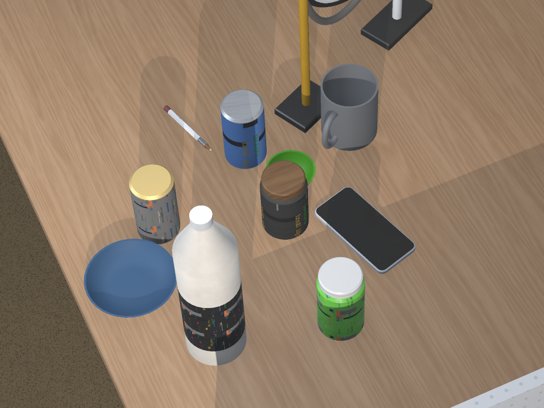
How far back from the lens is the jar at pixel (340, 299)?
I'd estimate 221 centimeters.
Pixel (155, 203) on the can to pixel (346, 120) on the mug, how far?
That's roughly 33 centimeters.
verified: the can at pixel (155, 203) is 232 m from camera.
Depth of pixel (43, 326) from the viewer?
330 centimeters from the camera.
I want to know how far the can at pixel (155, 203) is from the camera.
It looks closer to 232 centimeters, so I'd double-check that 232 m.
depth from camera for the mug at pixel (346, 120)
244 centimeters, roughly.
